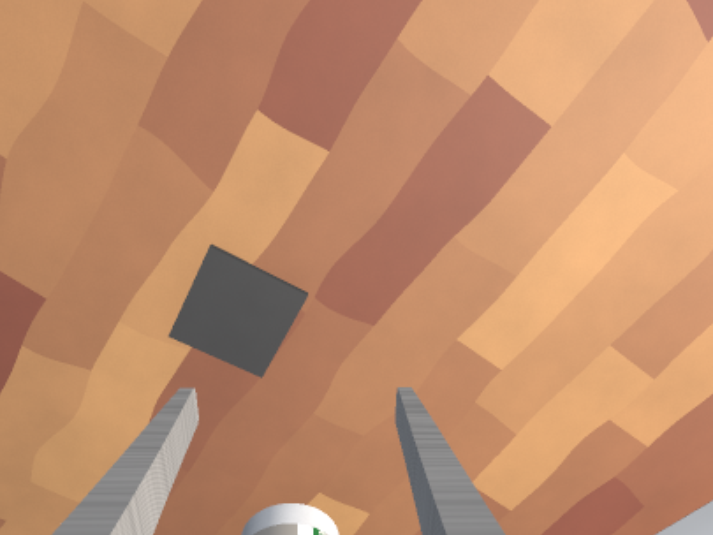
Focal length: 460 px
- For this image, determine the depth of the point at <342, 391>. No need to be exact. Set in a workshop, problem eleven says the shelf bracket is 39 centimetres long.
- 23 centimetres
